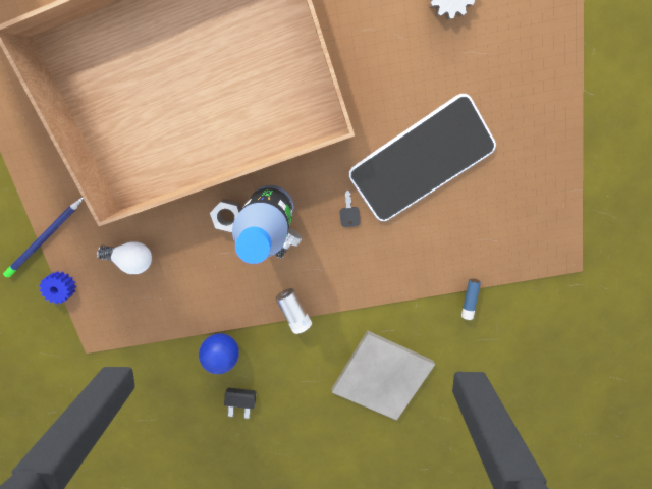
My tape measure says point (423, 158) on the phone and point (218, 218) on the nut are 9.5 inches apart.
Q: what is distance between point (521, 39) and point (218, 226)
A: 15 inches.
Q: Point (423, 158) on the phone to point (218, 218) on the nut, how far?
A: 9.5 inches.
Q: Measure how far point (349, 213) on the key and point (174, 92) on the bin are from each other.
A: 9.1 inches.
